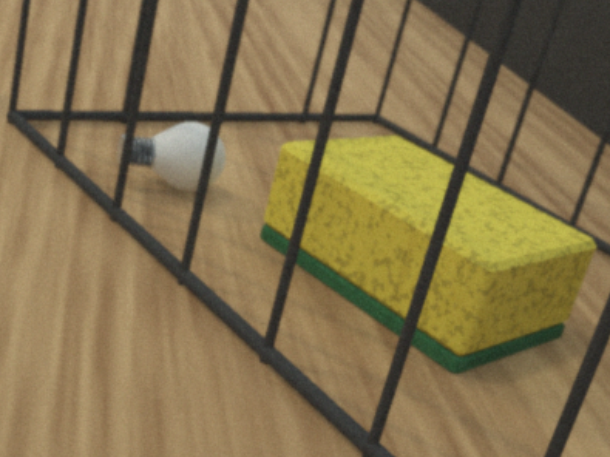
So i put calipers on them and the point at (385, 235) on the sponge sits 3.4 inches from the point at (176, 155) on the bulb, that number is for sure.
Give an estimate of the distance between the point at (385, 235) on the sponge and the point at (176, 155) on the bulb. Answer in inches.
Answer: 3.4
